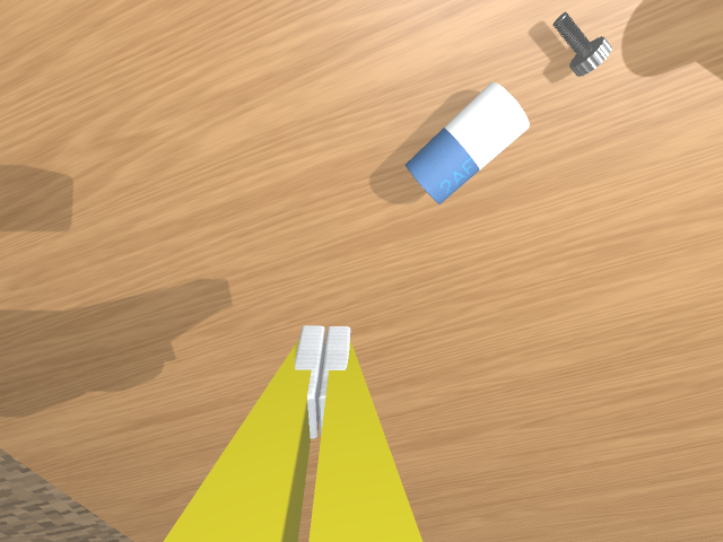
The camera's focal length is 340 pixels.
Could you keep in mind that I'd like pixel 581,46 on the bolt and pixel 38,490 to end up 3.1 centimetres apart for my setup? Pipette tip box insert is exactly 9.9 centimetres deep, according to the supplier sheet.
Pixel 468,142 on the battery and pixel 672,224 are 14 centimetres apart.
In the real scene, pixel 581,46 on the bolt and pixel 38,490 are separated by 259.2 centimetres, point to point.
